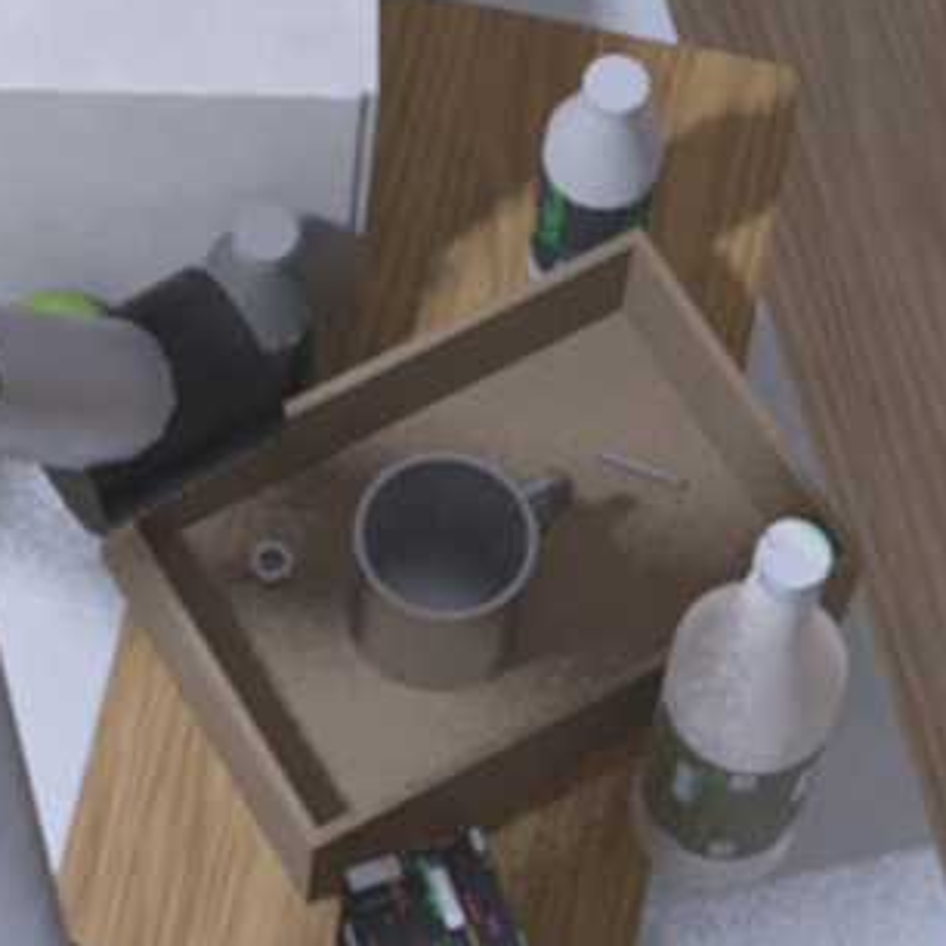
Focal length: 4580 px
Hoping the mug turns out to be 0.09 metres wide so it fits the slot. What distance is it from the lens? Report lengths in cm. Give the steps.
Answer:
True size ≈ 9.0 cm
Edge pixels: (357, 529), (524, 594)
Size in pixels = √((524 − 357)² + (594 − 529)²) = 179 px
Depth = focal length × true size ÷ size in pixels = 4580 × 9.0 ÷ 179 = 230.3 cm
